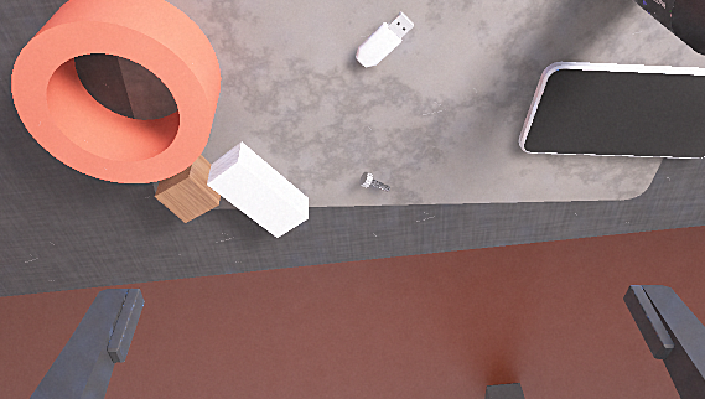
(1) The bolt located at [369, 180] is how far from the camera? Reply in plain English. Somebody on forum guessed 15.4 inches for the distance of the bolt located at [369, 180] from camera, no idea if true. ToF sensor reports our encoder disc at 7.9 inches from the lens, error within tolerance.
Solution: Measured from the camera, the bolt located at [369, 180] is 16.1 inches away.
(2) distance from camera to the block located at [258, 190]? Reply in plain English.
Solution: Relative to the camera, the block located at [258, 190] sits at a depth of 15.3 inches.
